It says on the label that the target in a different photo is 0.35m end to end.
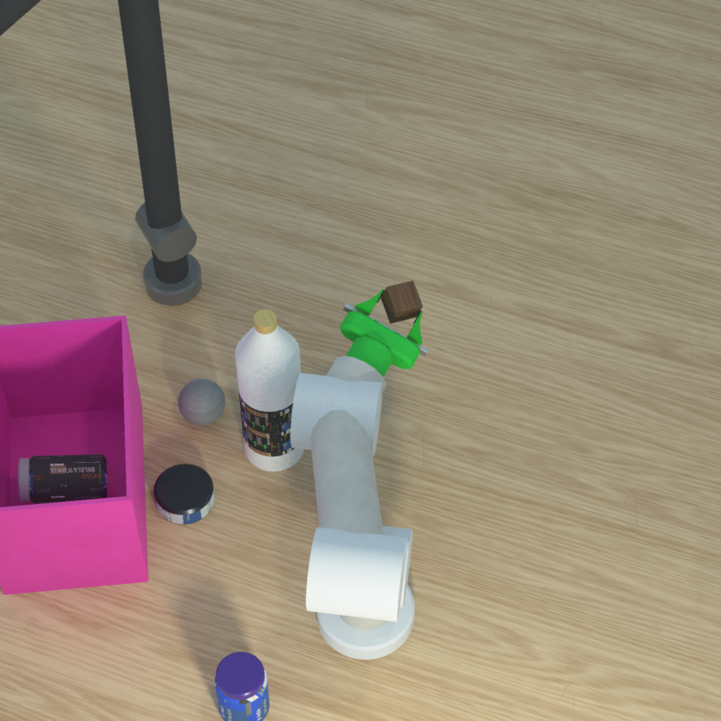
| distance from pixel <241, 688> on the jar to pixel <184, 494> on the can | 0.35m |
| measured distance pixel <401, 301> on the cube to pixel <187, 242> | 0.39m |
